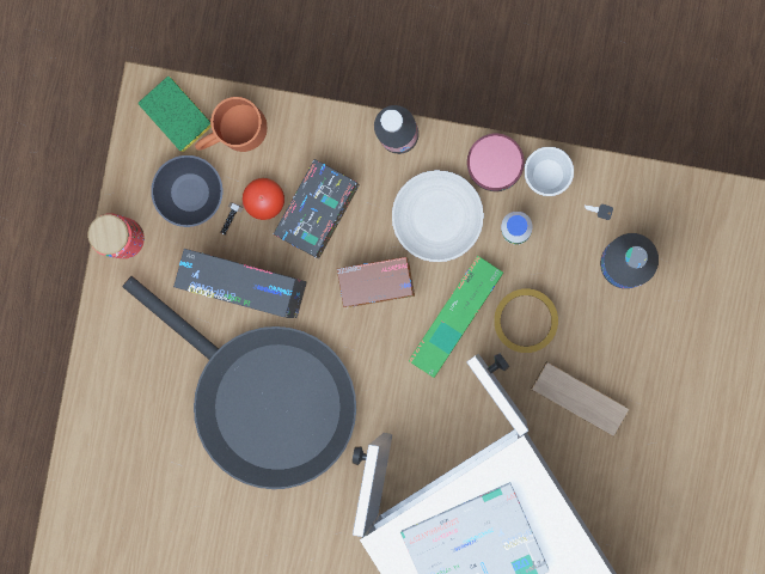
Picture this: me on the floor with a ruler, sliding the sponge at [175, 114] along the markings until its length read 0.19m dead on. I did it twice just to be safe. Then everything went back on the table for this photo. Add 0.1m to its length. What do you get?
0.29m
